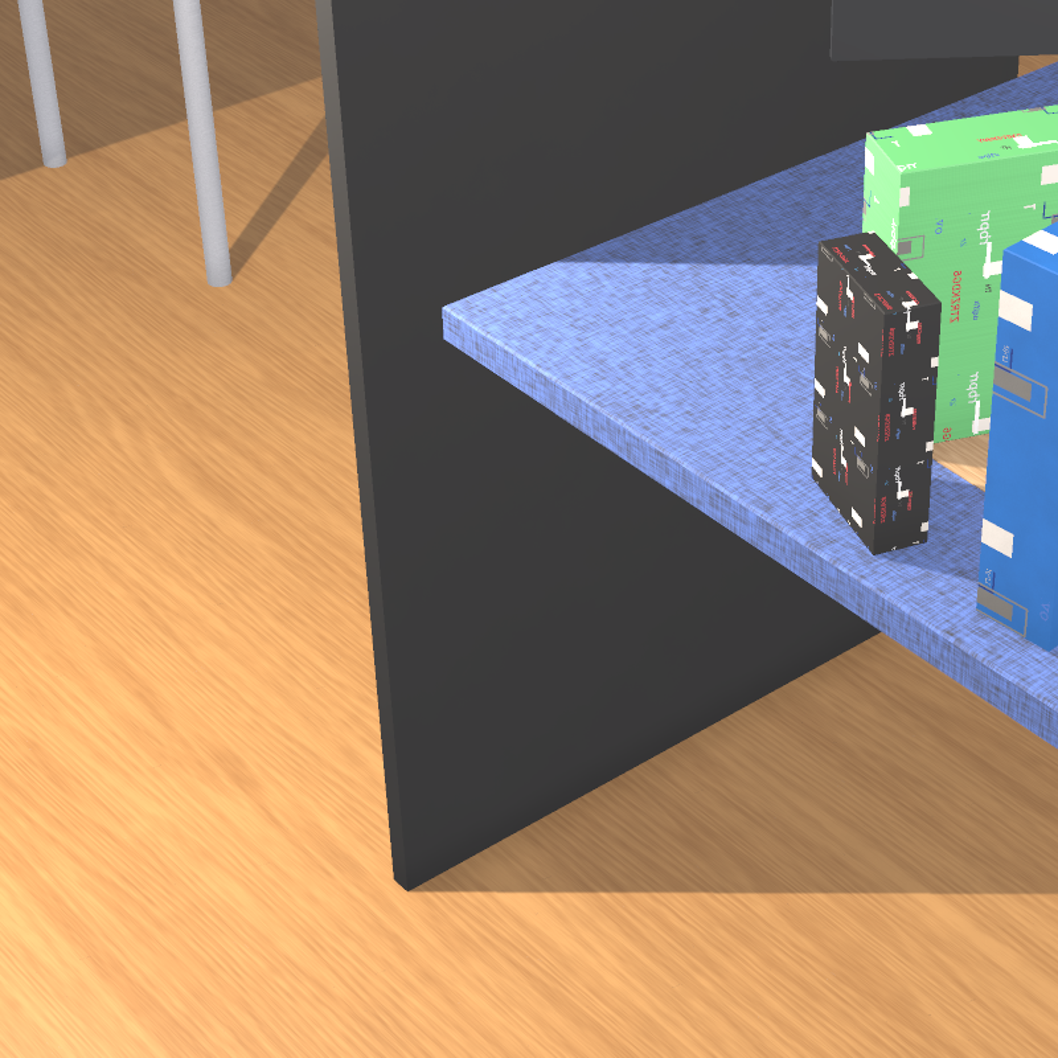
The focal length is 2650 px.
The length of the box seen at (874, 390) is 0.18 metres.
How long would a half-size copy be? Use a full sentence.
It works out to 0.09 metres.
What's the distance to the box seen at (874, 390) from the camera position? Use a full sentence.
The box seen at (874, 390) sits 1.47 metres from the camera.
